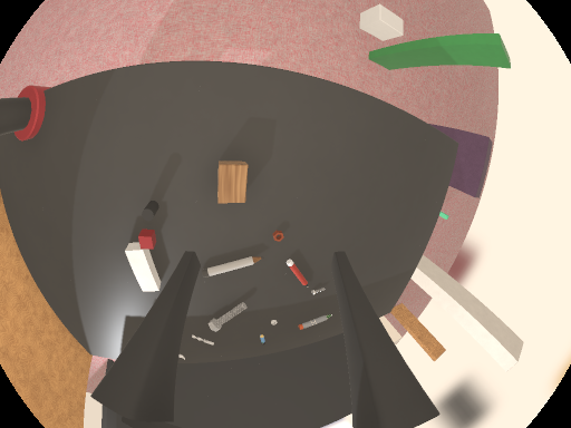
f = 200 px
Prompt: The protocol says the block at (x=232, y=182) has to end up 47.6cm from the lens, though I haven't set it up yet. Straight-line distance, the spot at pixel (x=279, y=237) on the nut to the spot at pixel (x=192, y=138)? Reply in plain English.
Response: Measured point to point, the spot at pixel (x=279, y=237) on the nut and the spot at pixel (x=192, y=138) are 21.1cm apart.

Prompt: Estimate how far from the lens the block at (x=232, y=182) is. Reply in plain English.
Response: The camera sees the block at (x=232, y=182) at a depth of 25.1cm.

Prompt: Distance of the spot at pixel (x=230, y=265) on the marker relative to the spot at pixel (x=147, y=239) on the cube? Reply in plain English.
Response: As the crow flies, the spot at pixel (x=147, y=239) on the cube to the spot at pixel (x=230, y=265) on the marker is 14.4cm.

